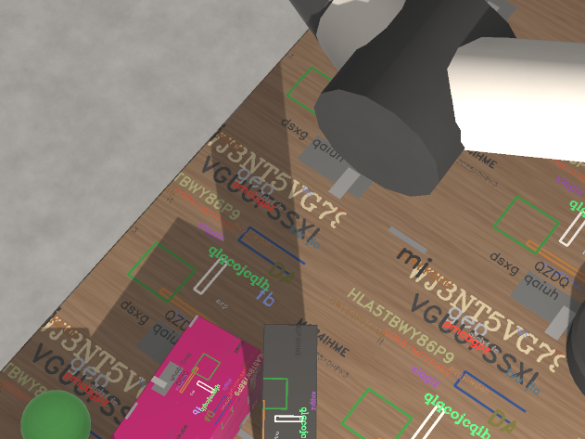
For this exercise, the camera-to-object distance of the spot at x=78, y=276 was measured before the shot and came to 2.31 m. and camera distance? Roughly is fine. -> 2.31 m
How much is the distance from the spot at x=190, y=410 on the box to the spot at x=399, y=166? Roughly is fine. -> About 0.33 m
